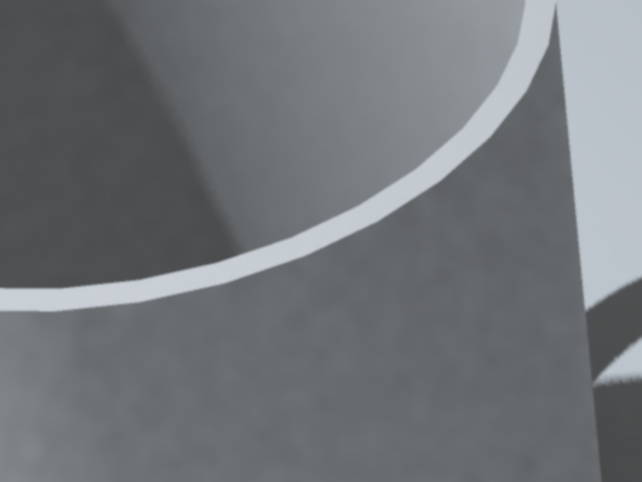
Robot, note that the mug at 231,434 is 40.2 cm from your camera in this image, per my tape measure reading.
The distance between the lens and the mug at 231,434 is 40.2 cm.
